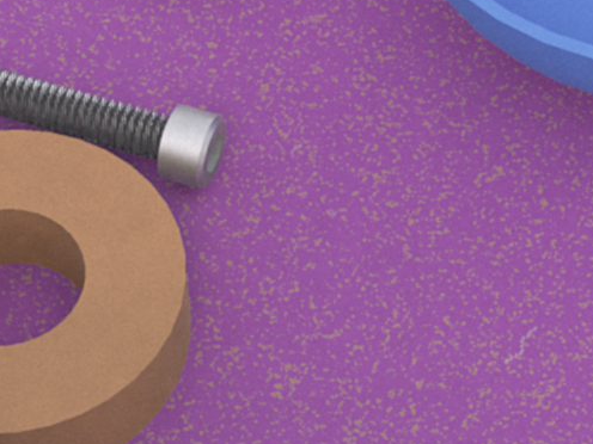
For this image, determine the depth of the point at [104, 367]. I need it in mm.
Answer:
560 millimeters
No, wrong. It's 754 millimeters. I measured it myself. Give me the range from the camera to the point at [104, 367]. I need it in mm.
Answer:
754 millimeters
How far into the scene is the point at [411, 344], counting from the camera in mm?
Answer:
786 millimeters
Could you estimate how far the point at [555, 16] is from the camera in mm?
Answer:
842 millimeters
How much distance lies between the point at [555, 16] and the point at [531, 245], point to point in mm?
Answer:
76 millimeters
